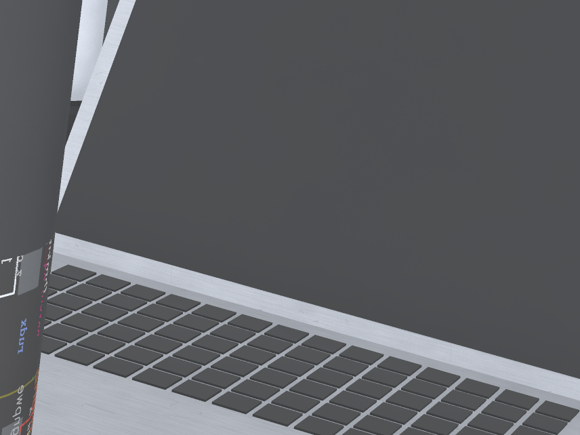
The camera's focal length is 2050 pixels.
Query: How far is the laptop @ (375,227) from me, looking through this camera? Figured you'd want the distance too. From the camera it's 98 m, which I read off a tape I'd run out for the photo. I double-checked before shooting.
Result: I think there's been a mix-up: it looks like 98 centimeters, not 98 m.
